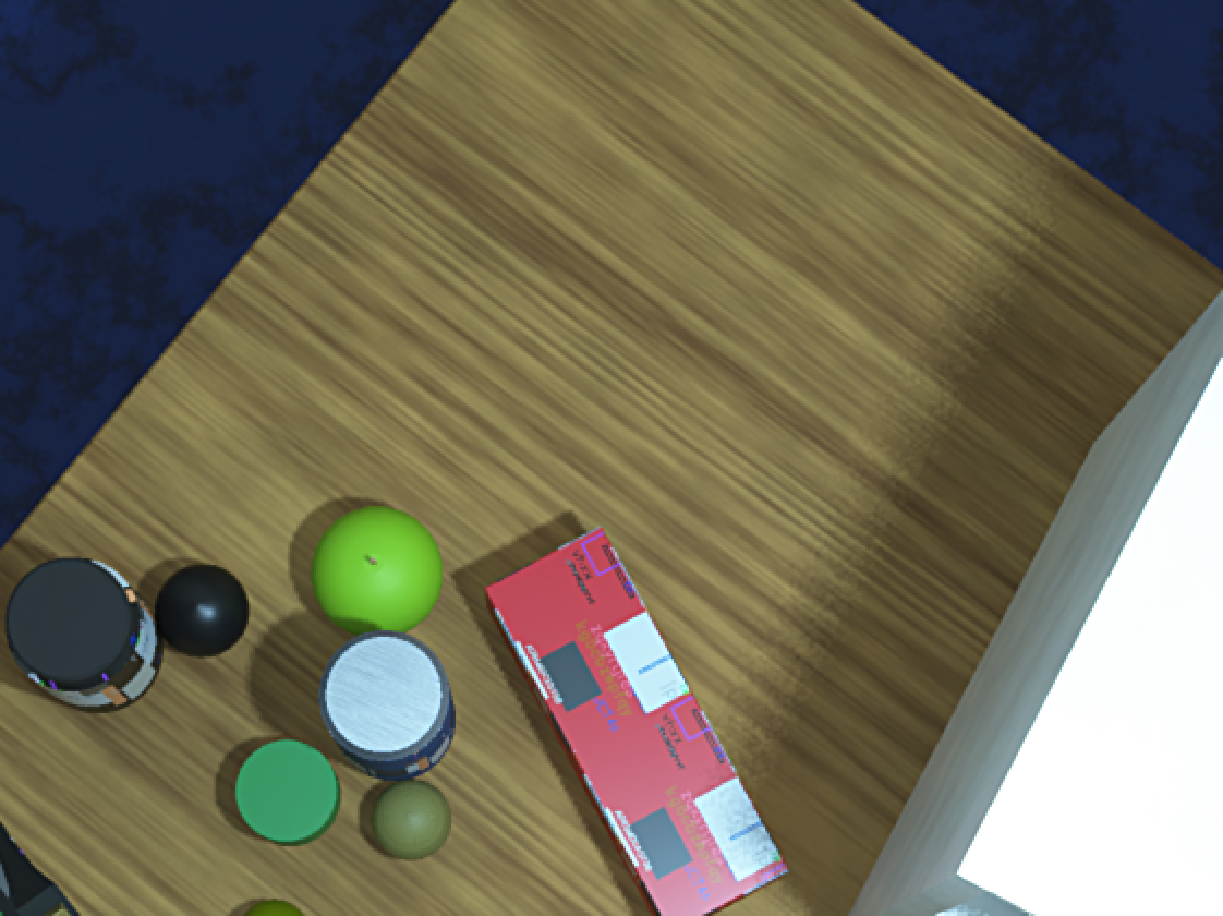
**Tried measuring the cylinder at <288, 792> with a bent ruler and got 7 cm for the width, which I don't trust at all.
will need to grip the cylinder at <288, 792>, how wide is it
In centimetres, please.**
approx. 6 cm

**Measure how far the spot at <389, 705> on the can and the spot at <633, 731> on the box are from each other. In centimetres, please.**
approx. 13 cm

